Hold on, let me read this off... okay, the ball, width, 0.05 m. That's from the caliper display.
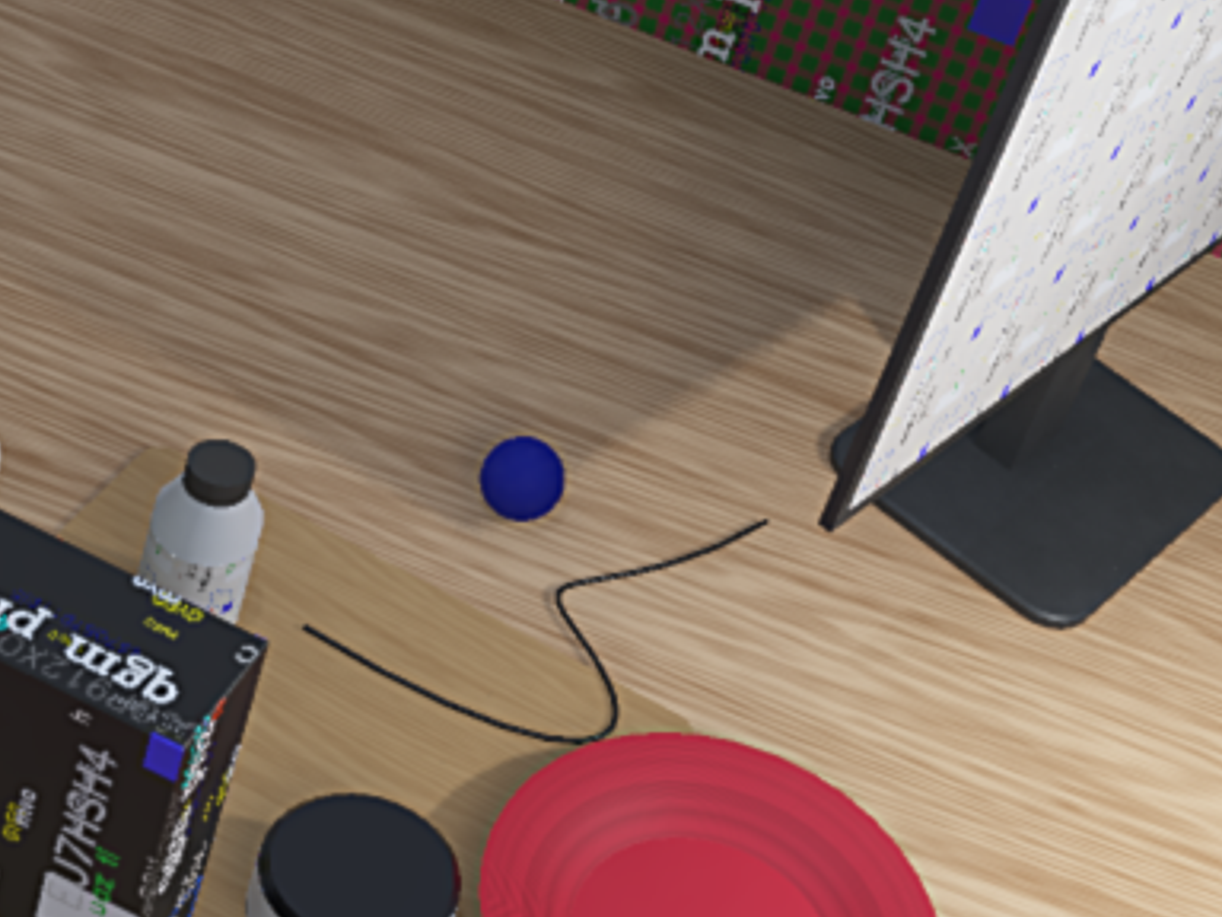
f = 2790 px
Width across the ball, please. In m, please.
The true width of the ball is 0.05 m.

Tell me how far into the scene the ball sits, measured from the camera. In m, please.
The distance from the camera to the ball is 1.694 m.

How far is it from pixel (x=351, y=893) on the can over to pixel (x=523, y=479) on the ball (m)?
As the crow flies, pixel (x=351, y=893) on the can to pixel (x=523, y=479) on the ball is 0.342 m.

